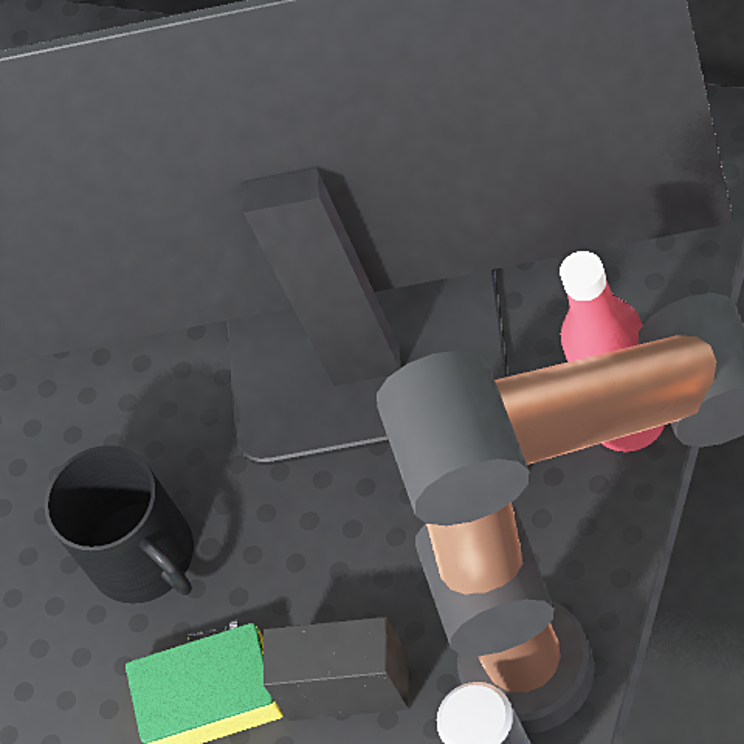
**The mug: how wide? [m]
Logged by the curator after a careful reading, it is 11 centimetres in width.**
0.11 m

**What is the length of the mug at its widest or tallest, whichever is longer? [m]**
roughly 0.17 m

